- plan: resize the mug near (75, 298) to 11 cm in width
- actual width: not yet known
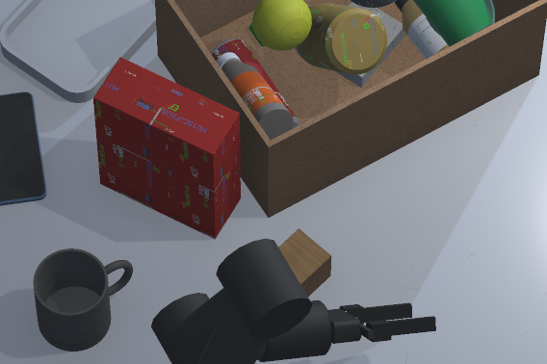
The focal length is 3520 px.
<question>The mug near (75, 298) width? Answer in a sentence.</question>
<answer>The mug near (75, 298) measures 9 cm across.</answer>
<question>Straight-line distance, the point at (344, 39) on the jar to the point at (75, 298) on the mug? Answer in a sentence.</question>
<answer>The point at (344, 39) on the jar and the point at (75, 298) on the mug are 43 cm apart.</answer>
